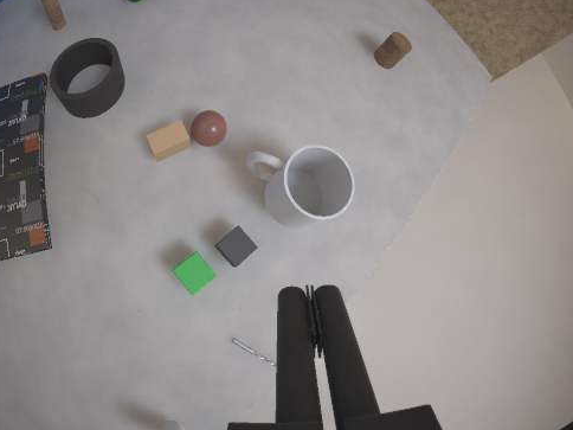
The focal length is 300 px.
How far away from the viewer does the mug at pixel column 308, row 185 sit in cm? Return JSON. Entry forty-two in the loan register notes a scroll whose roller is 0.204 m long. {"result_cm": 37.1}
